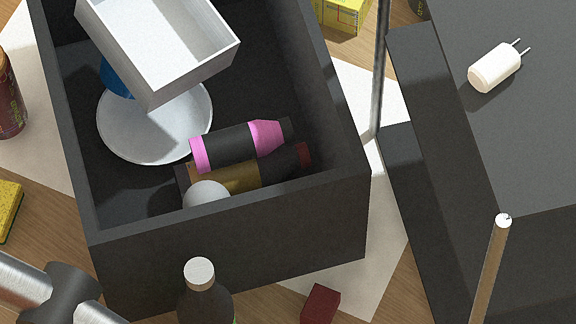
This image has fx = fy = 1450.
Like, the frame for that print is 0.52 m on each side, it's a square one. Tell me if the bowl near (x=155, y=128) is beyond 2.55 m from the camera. No
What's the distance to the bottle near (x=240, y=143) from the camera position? About 1.66 m
